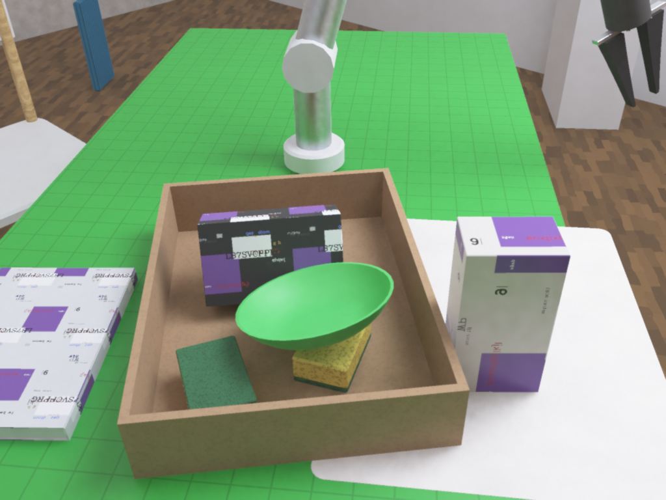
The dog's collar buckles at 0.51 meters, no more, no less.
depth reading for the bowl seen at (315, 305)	0.724 meters
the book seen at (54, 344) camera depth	0.711 meters
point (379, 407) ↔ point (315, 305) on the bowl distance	0.177 meters
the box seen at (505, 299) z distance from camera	0.597 meters
